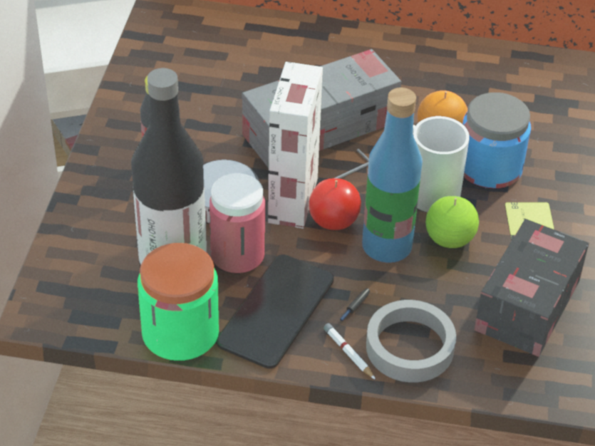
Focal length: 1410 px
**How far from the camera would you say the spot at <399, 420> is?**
Roughly 2.5 m.

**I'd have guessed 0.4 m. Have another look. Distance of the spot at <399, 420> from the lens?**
It's roughly 2.5 m from the lens.

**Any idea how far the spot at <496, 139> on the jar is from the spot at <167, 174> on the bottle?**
~0.4 m

